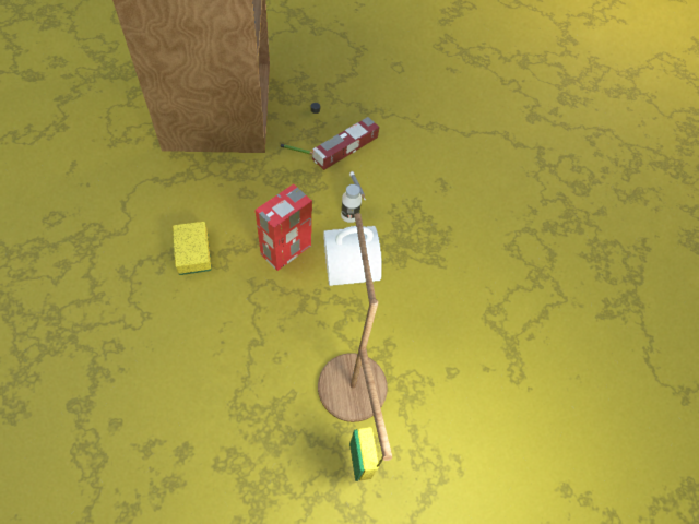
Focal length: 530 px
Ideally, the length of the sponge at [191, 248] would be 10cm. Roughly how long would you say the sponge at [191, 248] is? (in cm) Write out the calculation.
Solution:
Depth ≈ 113.1 cm
Opposite edges: (188, 224), (193, 272)
Size in pixels = √((193 − 188)² + (272 − 224)²) = 48 px
True size = depth × size in pixels / focal length = 113.1 × 48 / 530 = 10.2 cm
